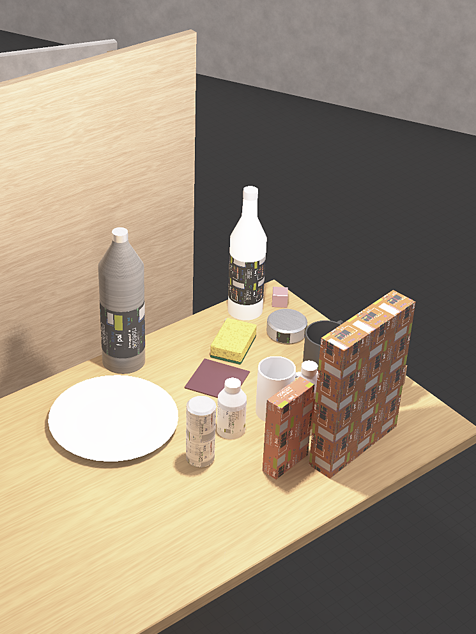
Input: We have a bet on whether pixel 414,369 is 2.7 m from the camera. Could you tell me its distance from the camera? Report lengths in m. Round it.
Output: 3.8 m, roughly.
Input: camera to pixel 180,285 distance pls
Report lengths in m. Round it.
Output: Its depth is about 2.9 m.
